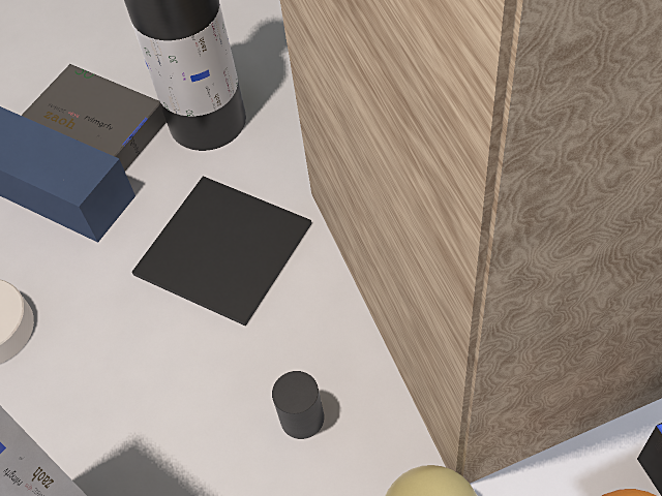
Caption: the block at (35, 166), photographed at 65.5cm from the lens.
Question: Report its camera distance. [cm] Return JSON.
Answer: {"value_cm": 65.5}

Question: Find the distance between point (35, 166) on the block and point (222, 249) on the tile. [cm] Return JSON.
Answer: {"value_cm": 14.1}

